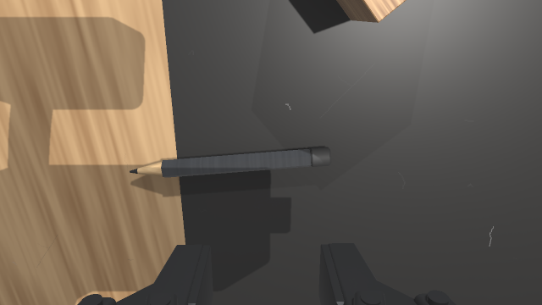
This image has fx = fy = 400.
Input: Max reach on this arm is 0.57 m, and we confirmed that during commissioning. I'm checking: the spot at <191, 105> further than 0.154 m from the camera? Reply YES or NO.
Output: YES.
